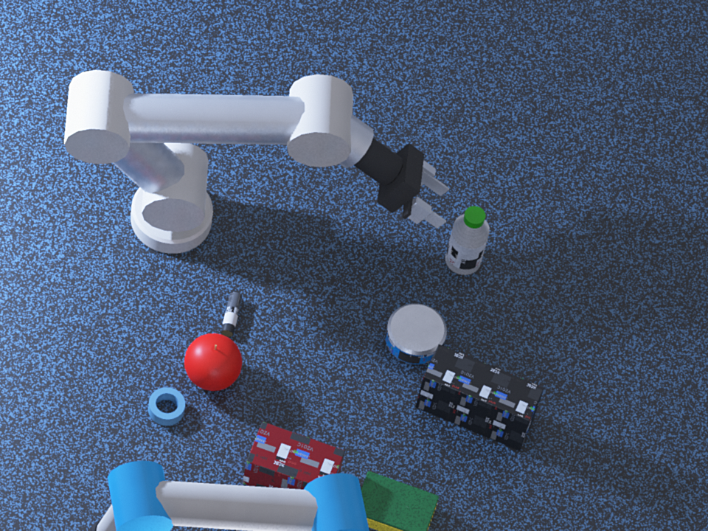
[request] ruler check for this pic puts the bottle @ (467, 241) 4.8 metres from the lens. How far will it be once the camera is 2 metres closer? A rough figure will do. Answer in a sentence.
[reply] Going by the figure you gave, it's 2.8 metres.
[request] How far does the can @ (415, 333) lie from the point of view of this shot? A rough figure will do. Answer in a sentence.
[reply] The camera is 4.8 metres from the can @ (415, 333).
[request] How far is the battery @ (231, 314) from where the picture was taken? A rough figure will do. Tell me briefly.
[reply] Depth: 4.8 metres.
